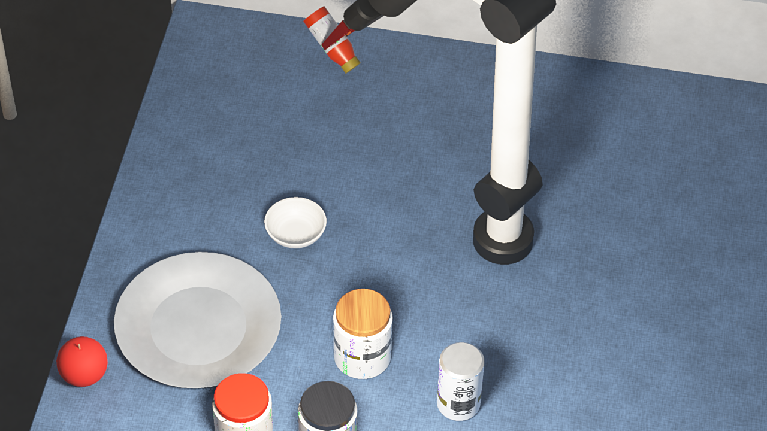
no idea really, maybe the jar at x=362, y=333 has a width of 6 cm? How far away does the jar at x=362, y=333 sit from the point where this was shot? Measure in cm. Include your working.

Real size ≈ 8.6 cm
Edges: (334, 333), (391, 333)
Apparent size = 391 − 334 = 57 px
Focal length ≈ 2030 px
Distance = focal length × real size / apparent size = 2030 × 8.6 / 57 = 306.3 cm
